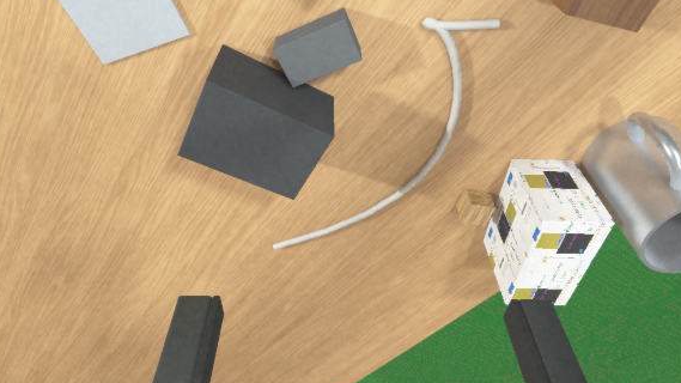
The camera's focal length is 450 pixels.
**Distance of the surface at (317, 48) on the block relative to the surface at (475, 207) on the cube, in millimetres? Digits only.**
196

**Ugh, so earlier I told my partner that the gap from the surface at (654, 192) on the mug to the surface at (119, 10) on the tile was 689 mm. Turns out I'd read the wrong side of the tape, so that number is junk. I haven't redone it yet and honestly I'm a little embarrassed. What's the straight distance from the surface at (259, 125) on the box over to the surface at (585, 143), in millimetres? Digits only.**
269

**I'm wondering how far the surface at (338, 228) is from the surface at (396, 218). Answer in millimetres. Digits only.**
57

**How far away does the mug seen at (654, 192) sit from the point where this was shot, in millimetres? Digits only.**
314

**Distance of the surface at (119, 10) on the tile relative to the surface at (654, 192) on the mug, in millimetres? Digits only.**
383

